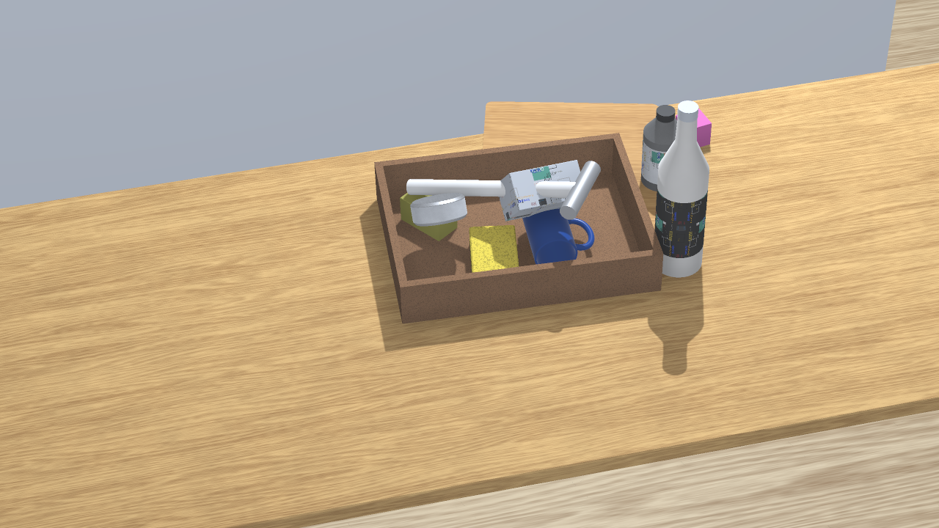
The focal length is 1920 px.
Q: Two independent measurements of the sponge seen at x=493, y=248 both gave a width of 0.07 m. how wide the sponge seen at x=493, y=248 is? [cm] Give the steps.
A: True span ~ 7.0 cm (your figure)
There's nothing to calculate: the width is 7.0 cm.
